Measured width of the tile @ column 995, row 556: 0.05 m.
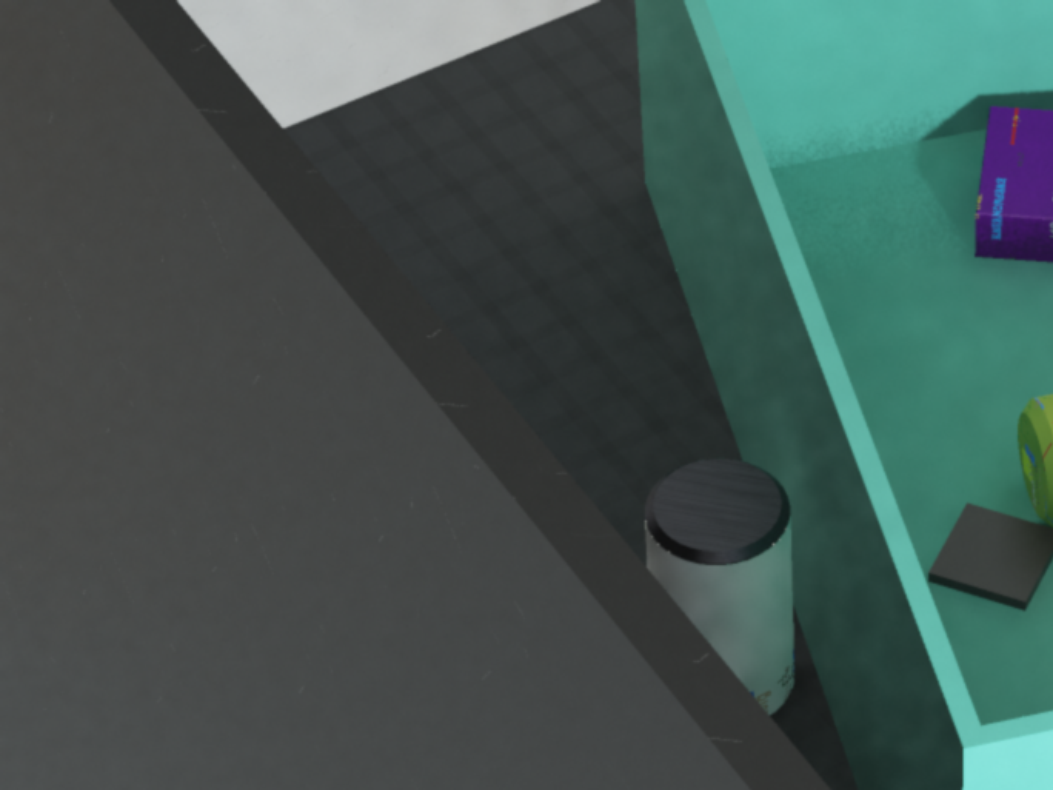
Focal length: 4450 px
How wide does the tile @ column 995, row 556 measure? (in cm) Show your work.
Actual size = 5.0 cm (your figure)
There's nothing to calculate: the width is 5.0 cm.
